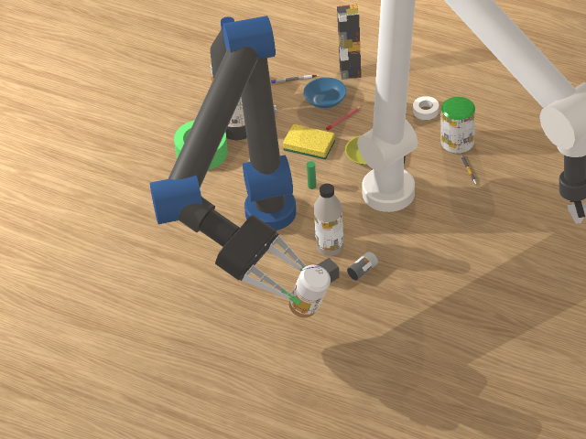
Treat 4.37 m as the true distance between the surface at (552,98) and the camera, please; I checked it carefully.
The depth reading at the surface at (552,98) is 4.37 m.
